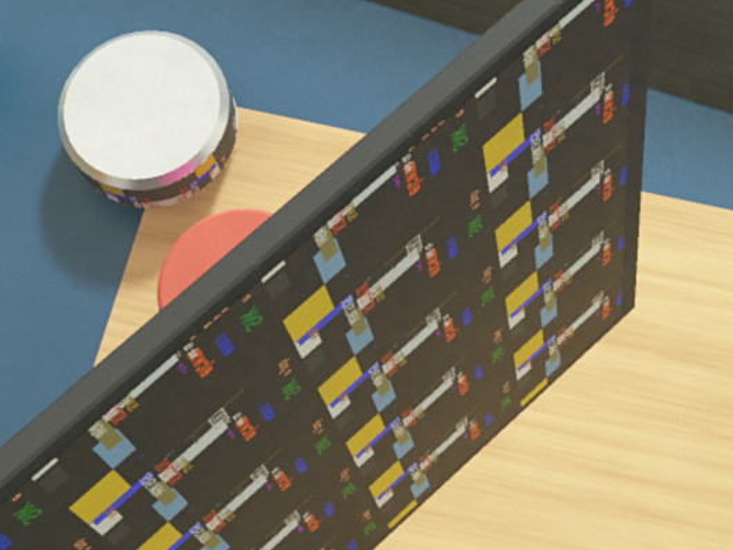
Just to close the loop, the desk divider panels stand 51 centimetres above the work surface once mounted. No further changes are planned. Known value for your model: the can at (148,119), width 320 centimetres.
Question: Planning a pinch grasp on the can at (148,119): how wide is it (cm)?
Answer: I think there's been a mix-up: it looks like 8.4 centimetres, not 320 centimetres.

